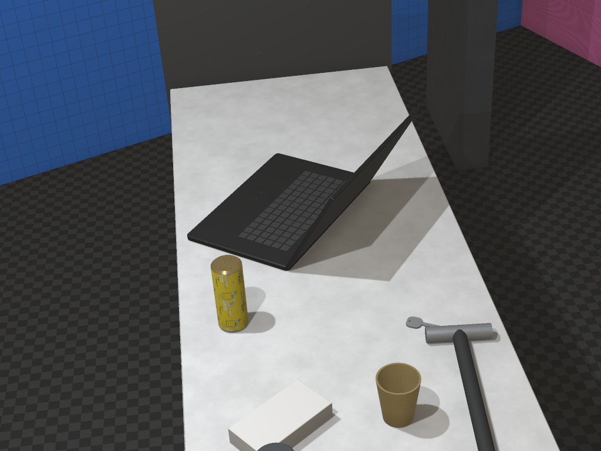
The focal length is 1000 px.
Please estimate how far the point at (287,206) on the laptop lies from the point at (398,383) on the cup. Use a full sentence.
In the real scene, the point at (287,206) on the laptop and the point at (398,383) on the cup are separated by 0.6 m, point to point.

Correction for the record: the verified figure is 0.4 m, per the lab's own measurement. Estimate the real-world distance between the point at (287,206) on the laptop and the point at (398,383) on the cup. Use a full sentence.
Between the point at (287,206) on the laptop and the point at (398,383) on the cup, the distance is 0.4 m.

